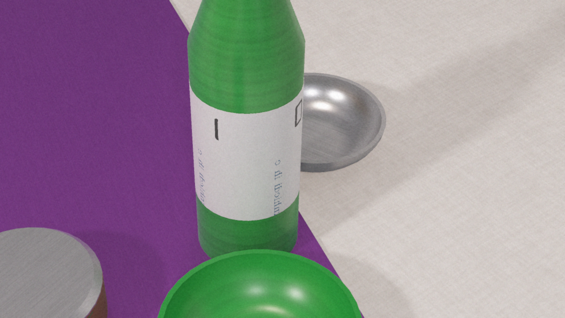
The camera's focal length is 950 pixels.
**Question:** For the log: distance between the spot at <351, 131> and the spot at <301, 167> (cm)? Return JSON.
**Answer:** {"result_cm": 6.5}

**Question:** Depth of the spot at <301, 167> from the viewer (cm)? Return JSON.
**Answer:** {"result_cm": 58.8}

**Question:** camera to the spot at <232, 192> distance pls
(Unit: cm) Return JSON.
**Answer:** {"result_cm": 51.1}

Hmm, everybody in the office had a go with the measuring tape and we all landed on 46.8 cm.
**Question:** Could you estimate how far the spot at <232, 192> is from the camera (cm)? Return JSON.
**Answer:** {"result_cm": 46.8}

